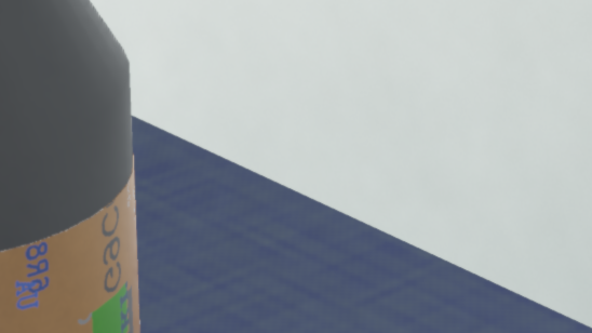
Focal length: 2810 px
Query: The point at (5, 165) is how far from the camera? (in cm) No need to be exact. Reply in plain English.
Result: The distance between the lens and the point at (5, 165) is 33 cm.
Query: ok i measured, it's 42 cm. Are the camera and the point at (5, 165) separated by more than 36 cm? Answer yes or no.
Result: Yes
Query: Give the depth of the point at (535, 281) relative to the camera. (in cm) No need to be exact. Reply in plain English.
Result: The scene depth at the point at (535, 281) is 101 cm.
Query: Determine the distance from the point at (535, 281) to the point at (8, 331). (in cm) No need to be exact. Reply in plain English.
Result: A string stretched from the point at (535, 281) to the point at (8, 331) would measure 59 cm.
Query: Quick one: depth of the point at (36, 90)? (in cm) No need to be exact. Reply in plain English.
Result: Measured from the camera, the point at (36, 90) is 42 cm away.
